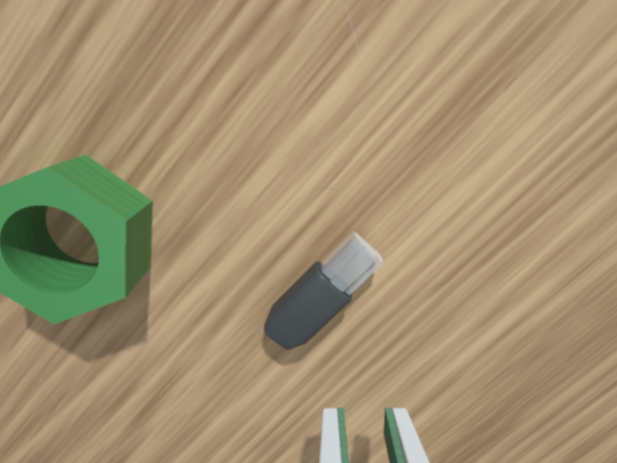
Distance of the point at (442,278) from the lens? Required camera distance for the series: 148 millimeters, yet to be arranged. Approximately 137 millimeters
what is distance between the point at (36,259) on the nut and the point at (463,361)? Approximately 141 millimeters
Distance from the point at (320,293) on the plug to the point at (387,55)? Approximately 70 millimeters
